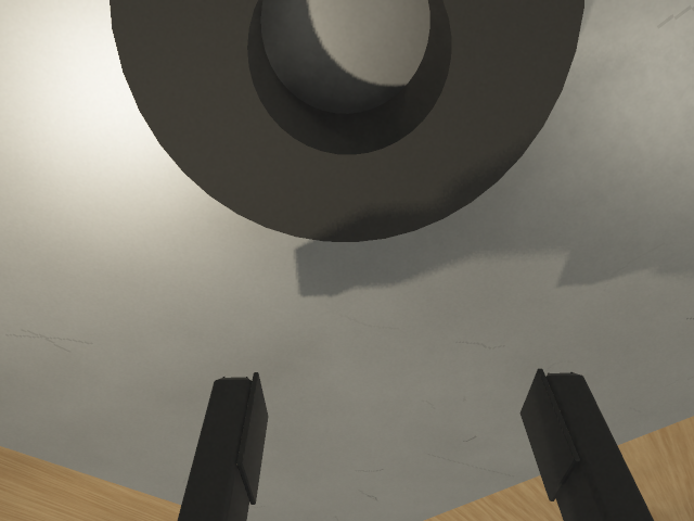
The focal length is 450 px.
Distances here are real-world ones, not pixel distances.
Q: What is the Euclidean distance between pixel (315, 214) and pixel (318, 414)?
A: 10.4cm.
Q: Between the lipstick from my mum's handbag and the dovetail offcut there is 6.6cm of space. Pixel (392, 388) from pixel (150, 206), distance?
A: 10cm.
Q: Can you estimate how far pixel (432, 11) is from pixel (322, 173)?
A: 3.5cm.
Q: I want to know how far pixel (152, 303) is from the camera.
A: 13cm.
